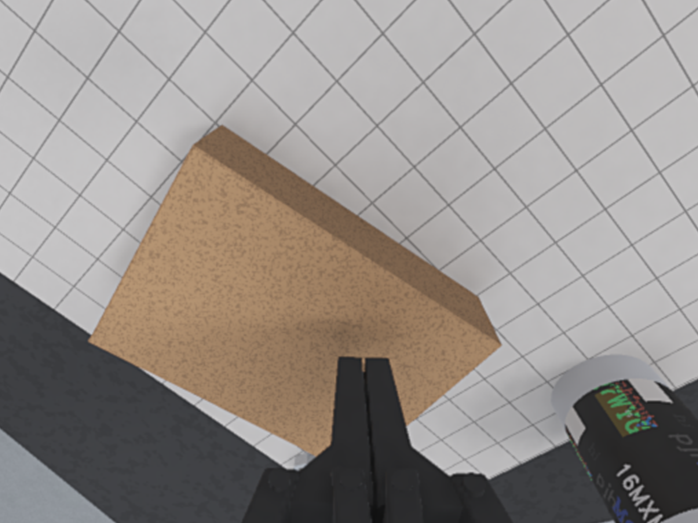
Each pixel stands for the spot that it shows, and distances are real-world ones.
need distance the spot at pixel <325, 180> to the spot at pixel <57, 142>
103 mm
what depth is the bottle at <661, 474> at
151 mm
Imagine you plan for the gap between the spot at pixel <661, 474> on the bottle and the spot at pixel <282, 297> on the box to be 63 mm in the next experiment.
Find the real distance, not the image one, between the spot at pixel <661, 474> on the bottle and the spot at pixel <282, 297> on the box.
142 mm
